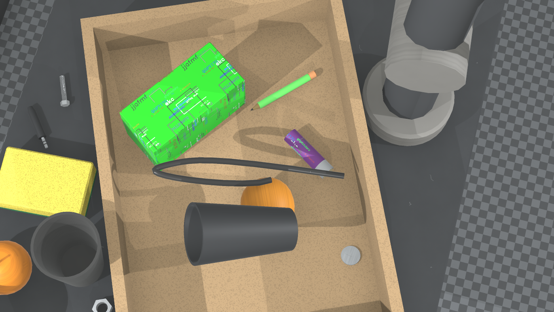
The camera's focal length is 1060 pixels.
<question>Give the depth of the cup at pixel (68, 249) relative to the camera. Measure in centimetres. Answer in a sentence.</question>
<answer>That's 120.6 cm.</answer>
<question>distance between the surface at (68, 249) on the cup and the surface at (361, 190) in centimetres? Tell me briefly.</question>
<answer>34 cm</answer>
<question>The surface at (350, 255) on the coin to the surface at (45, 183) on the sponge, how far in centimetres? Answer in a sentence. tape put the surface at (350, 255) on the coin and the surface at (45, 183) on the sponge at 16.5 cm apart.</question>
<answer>It comes to 16.5 cm.</answer>
